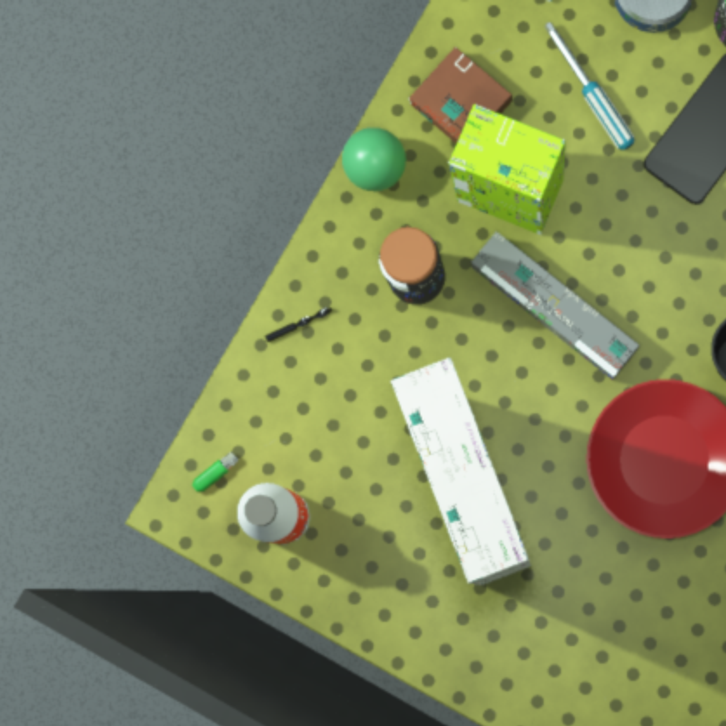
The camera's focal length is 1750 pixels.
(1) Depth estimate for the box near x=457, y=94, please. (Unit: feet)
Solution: approx. 6 feet
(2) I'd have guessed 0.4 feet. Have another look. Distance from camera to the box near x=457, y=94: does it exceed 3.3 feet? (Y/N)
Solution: Y
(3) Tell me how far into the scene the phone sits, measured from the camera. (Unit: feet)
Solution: approx. 6.1 feet
